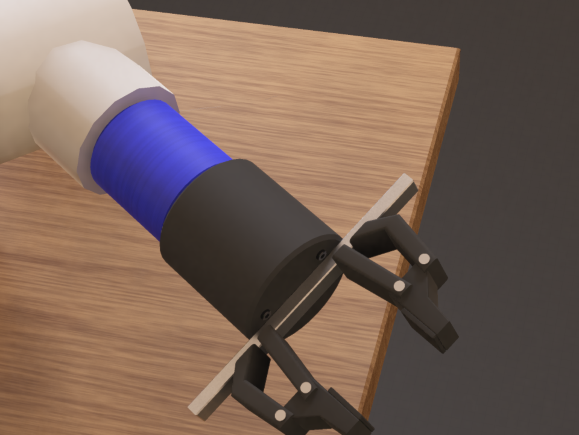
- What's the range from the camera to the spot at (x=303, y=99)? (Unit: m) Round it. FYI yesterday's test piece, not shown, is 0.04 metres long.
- roughly 0.88 metres
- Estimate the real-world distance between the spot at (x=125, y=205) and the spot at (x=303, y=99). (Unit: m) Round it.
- roughly 0.29 metres
